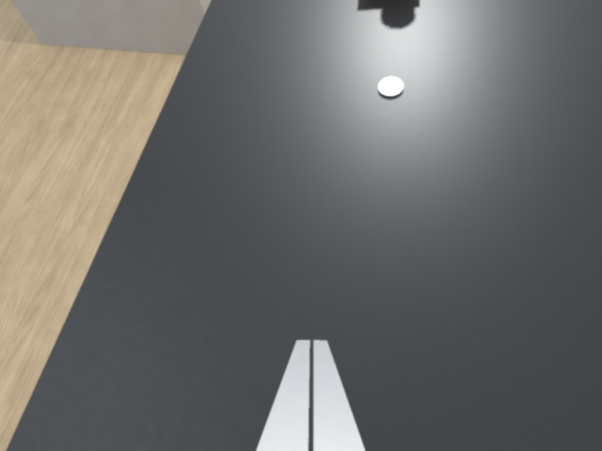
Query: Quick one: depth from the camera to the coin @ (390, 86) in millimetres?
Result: It's roughly 392 mm from the lens.
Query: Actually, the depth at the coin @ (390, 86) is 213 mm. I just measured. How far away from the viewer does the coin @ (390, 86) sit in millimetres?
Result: Using the given value, 213 mm.
